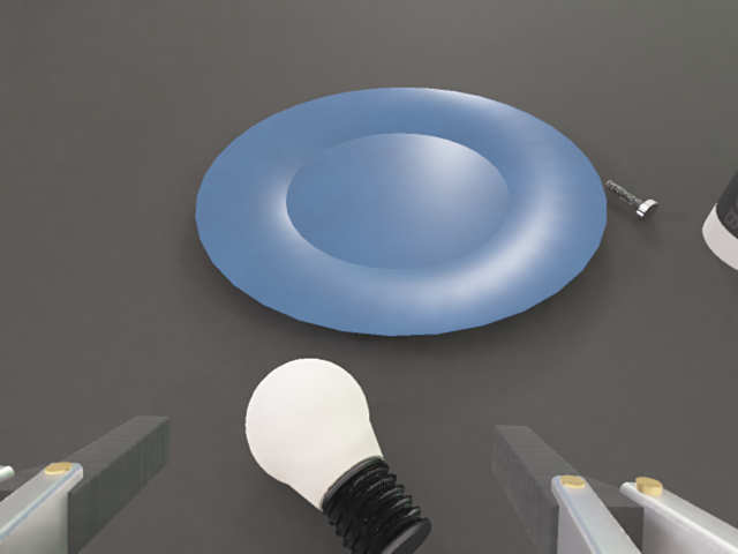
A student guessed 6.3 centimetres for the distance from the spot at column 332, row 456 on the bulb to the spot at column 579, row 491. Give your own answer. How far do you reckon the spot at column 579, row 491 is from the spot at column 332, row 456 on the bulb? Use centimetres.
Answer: 8 cm or so.
